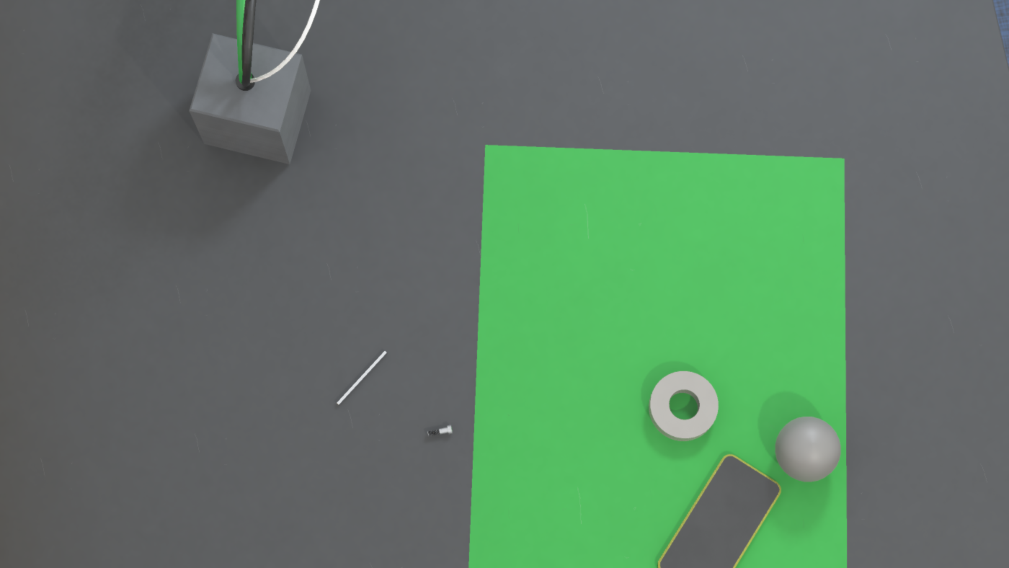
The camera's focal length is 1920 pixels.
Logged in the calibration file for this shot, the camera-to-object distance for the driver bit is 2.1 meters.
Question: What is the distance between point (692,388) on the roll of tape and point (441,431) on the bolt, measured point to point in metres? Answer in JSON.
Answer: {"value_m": 0.28}

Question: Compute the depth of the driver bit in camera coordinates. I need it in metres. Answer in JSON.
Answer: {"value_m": 2.1}

